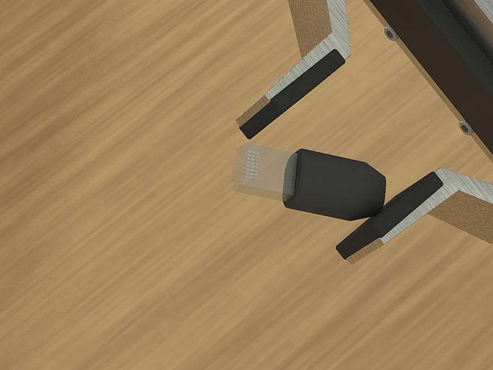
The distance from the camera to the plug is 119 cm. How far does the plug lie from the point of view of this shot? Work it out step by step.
Distance from the camera = 119.0 cm (given)
So the depth is 119.0 cm.
